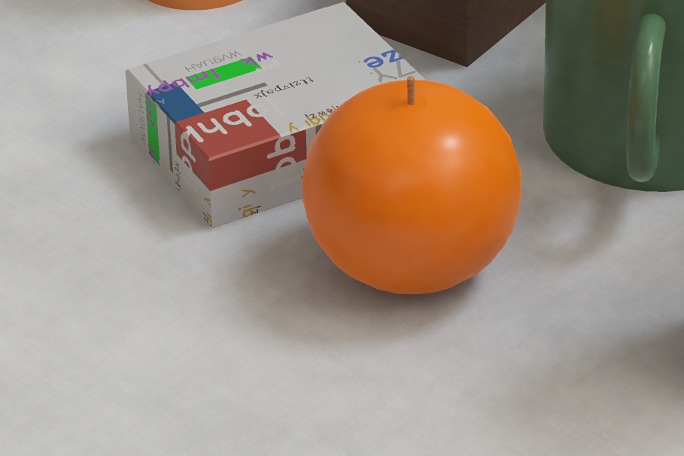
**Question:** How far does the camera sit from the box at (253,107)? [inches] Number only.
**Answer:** 45.3

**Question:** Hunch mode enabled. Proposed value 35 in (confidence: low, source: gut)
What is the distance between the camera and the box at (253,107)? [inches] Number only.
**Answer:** 45.3

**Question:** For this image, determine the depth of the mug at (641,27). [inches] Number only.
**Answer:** 43.5

